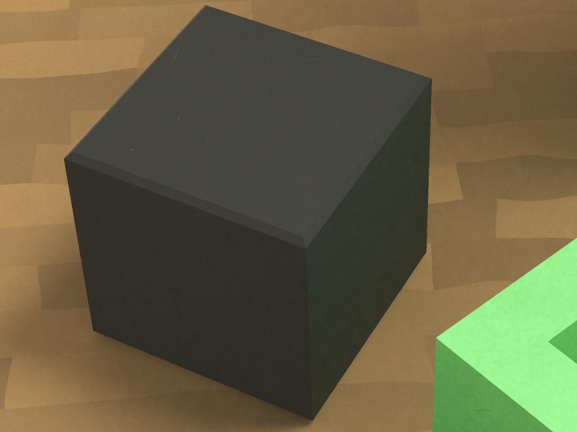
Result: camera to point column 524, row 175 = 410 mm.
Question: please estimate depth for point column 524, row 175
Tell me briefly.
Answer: 410 mm from the camera.

